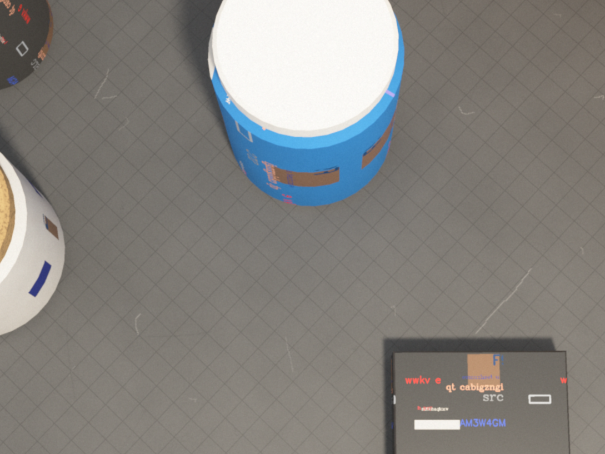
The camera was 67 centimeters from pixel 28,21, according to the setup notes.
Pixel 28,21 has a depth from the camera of 67 centimeters.
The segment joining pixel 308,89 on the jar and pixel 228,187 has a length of 15.3 centimeters.
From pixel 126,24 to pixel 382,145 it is 17 centimeters.
